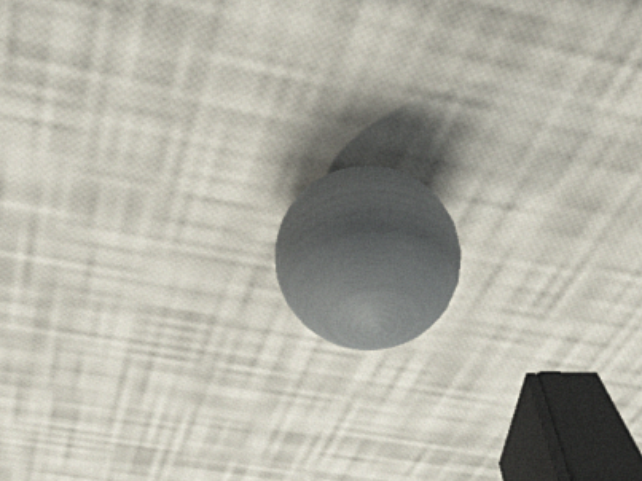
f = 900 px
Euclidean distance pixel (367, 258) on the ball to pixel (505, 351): 3.7 inches
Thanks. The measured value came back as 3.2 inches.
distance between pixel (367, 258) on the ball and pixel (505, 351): 3.2 inches
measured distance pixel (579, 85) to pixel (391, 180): 1.5 inches
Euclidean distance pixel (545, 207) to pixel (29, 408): 5.5 inches
